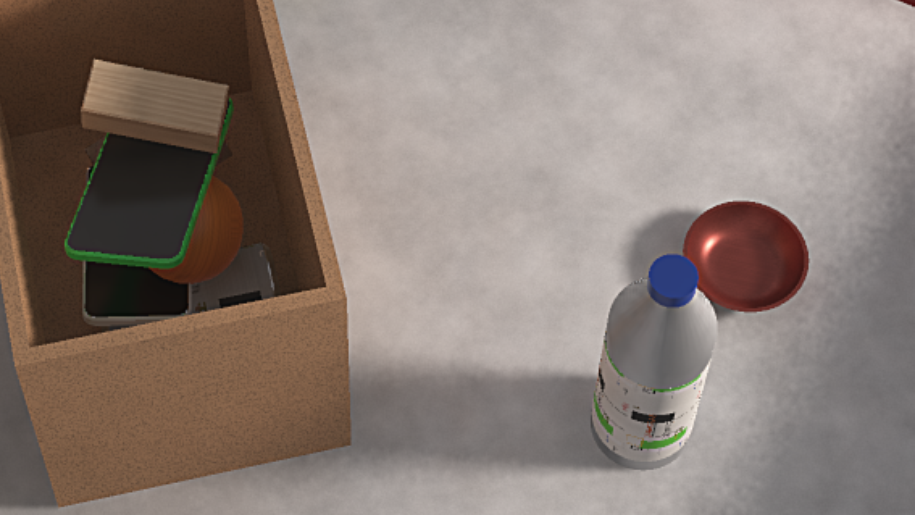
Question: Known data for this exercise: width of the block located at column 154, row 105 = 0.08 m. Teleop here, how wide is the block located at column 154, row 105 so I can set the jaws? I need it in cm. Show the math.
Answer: Real span ≈ 8.0 cm, as given
There's nothing to calculate: the width is 8.0 cm.
